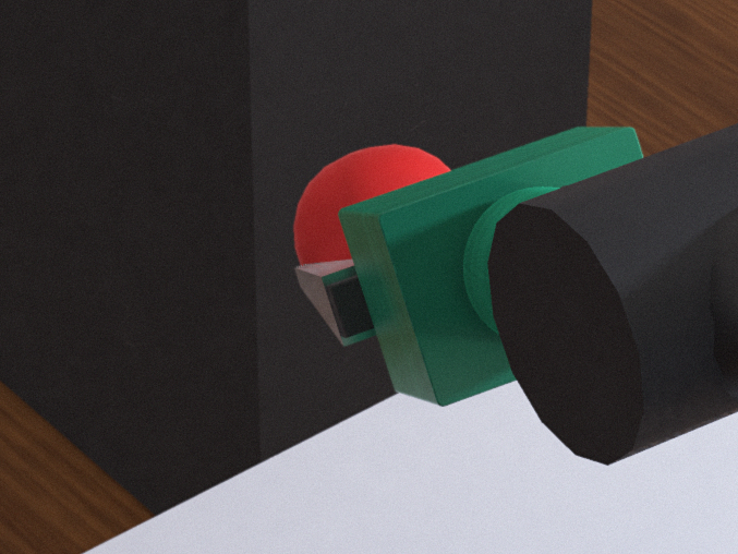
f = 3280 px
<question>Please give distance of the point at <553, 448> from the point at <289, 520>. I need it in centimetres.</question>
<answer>11.6 cm</answer>
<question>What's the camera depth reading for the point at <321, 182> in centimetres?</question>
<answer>107.9 cm</answer>
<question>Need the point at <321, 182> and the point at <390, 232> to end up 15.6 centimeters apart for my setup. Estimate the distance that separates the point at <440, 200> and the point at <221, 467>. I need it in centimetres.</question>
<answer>148.3 cm</answer>
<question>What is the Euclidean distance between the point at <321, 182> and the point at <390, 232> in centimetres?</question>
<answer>16.8 cm</answer>
